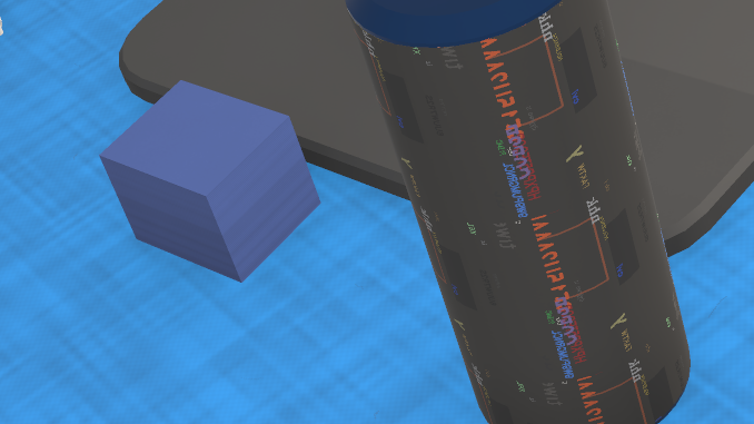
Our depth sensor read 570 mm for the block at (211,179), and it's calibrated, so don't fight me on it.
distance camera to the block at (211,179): 570 mm.
